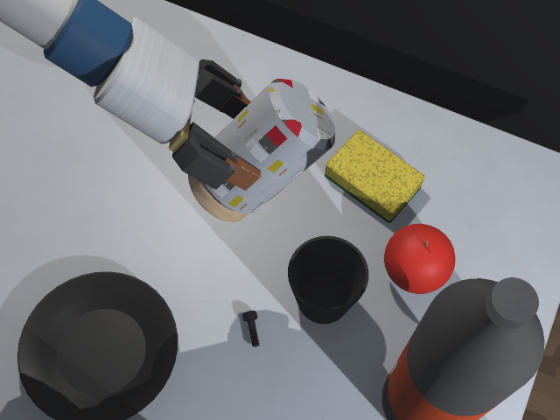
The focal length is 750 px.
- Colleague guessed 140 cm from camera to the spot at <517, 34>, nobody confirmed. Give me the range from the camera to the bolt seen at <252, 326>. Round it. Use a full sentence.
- In camera coordinates, the bolt seen at <252, 326> has a depth of 78 cm.
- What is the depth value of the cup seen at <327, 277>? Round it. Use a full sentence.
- The depth of the cup seen at <327, 277> is 81 cm.
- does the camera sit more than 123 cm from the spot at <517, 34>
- No
